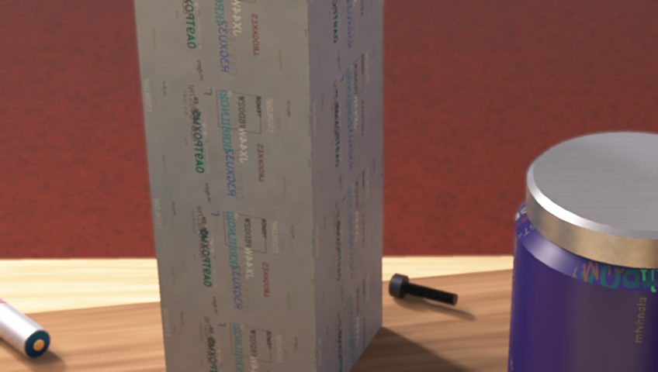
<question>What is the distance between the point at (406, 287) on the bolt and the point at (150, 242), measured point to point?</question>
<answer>182.2 cm</answer>
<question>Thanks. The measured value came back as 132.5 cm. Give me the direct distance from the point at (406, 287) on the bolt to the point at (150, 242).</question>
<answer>132.5 cm</answer>
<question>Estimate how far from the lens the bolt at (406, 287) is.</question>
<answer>47.6 cm</answer>
